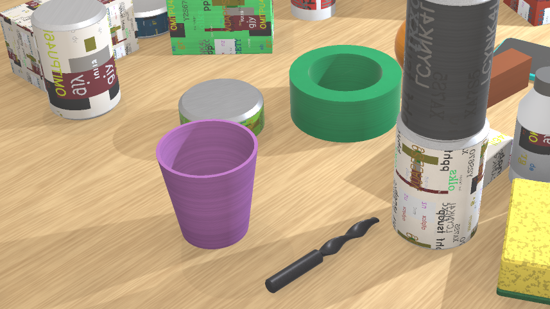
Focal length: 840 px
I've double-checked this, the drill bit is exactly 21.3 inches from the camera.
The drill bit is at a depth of 21.3 inches.
